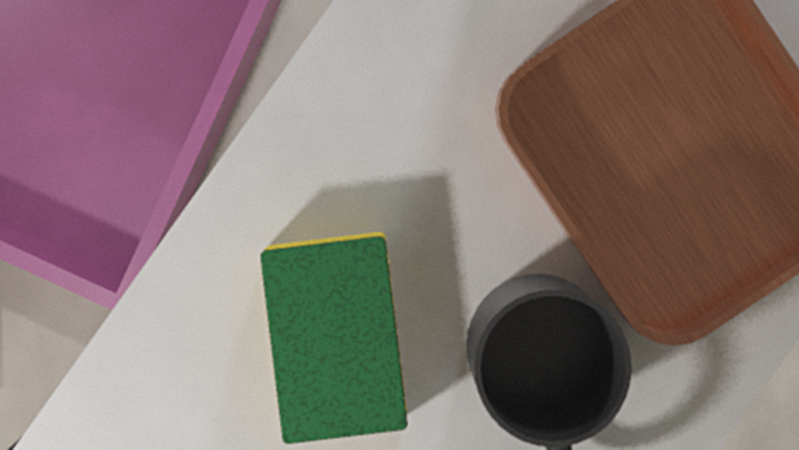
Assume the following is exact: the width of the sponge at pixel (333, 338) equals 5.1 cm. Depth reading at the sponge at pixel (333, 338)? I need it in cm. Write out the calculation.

Actual size ≈ 5.1 cm, as given
Endpoints: (270, 345), (396, 330)
Size in pixels = √((396 - 270)² + (345 - 330)²) = 127 px
Focal length ≈ 1750 px
Depth = focal length · actual size / size in pixels = 1750 · 5.1 / 127 = 70.3 cm
